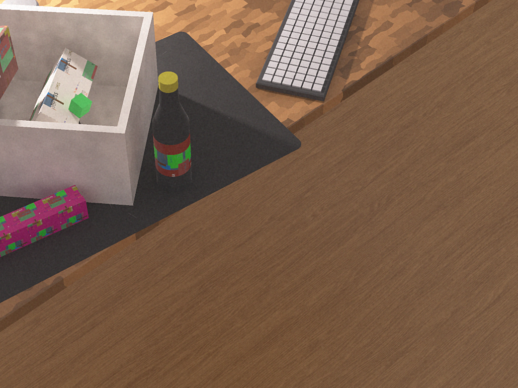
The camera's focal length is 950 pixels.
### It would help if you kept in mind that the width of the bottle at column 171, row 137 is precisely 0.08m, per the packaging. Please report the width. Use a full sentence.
The bottle at column 171, row 137 measures 0.08m across.

